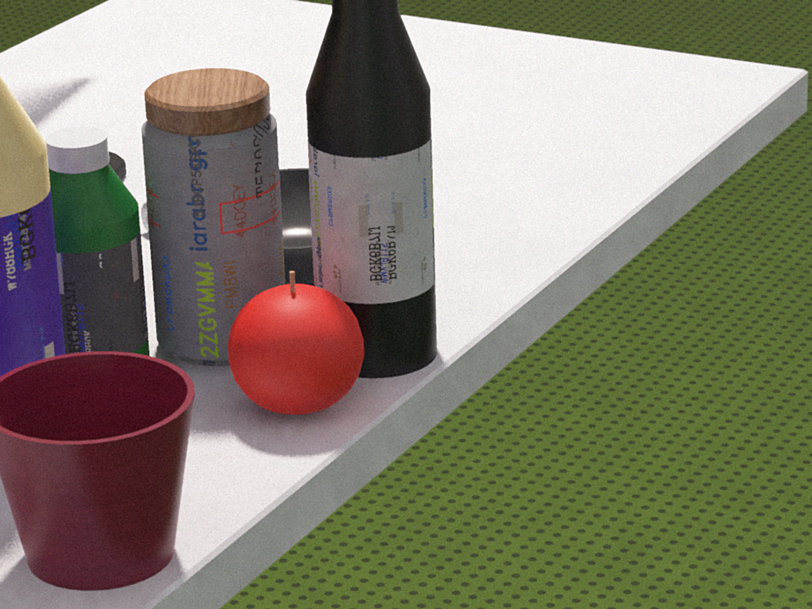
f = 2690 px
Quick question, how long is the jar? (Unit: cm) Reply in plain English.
close to 14.7 centimetres

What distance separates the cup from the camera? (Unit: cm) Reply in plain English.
The depth is 110.6 centimetres.

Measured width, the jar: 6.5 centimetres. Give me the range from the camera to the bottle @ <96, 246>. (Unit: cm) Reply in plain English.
It's 129.1 centimetres away.

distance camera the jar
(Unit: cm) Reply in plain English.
129.8 centimetres from the camera.

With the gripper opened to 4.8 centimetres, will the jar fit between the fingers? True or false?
False.

